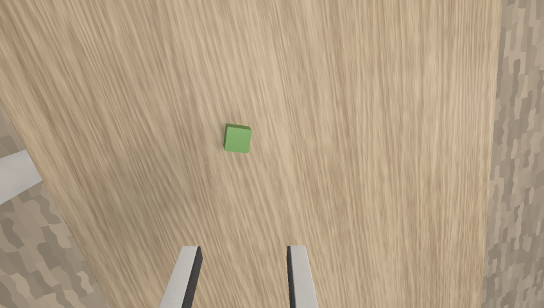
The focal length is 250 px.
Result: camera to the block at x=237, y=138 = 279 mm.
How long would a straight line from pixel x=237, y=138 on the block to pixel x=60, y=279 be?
around 1101 mm
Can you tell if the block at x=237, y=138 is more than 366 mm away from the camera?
no
